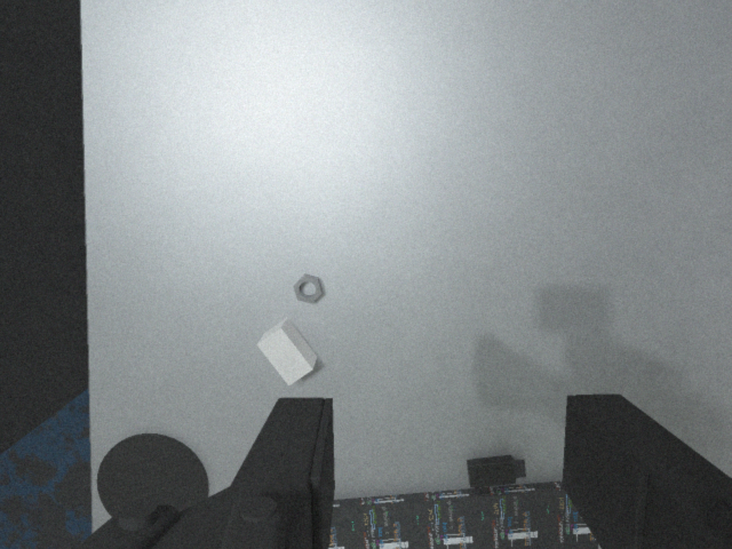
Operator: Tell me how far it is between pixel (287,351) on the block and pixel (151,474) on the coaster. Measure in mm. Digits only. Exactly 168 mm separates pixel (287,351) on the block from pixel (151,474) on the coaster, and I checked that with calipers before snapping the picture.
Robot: 168
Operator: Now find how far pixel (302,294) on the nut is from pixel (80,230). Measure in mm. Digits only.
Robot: 805
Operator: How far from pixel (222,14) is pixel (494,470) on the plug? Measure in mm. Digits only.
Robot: 401
